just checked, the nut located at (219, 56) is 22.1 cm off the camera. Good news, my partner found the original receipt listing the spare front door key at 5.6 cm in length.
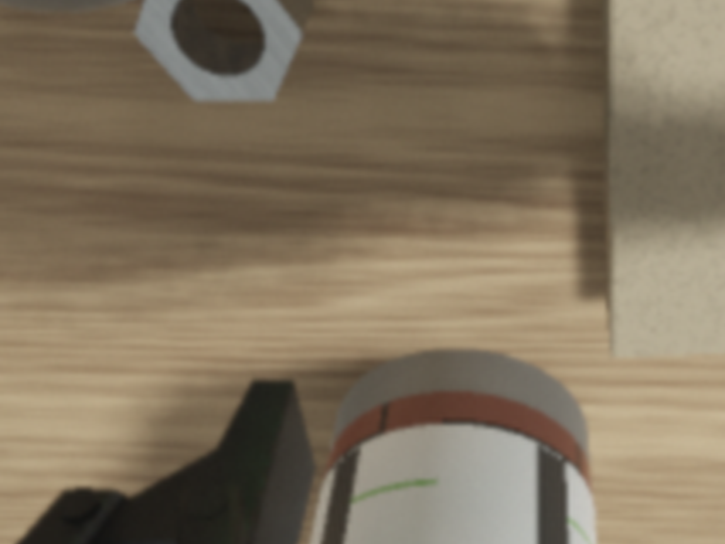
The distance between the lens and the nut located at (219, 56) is 22.1 cm.
